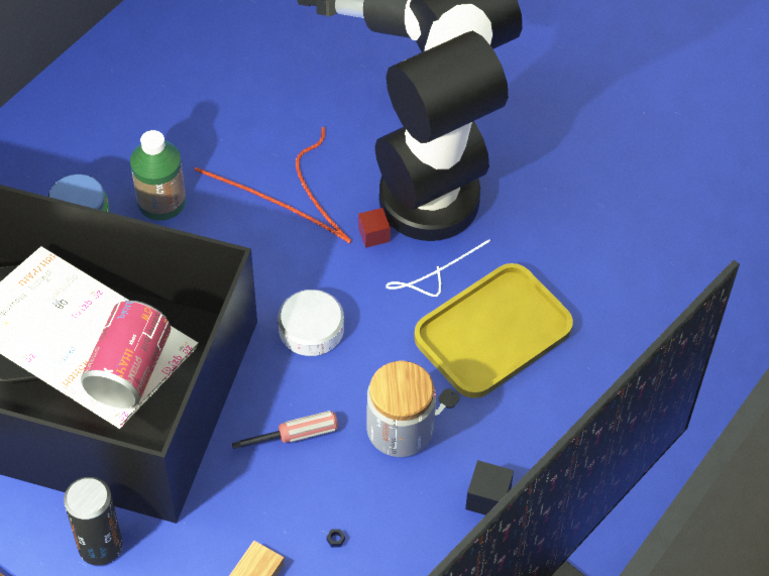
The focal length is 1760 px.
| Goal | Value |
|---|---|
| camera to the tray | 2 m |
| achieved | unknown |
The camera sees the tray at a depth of 2.3 m.
